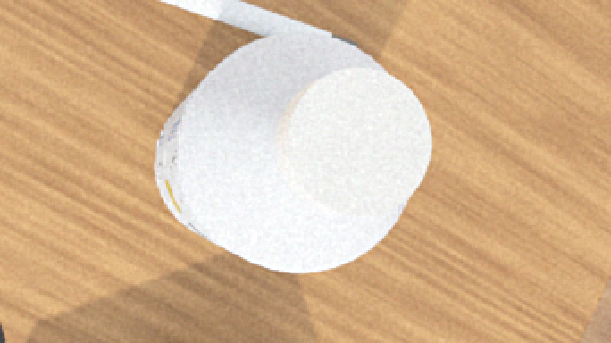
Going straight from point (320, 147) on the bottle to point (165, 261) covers 17.4 cm.
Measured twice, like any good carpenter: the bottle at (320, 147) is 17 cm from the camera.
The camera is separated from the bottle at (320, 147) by 17 cm.
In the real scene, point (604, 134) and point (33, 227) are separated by 24.3 cm, point to point.
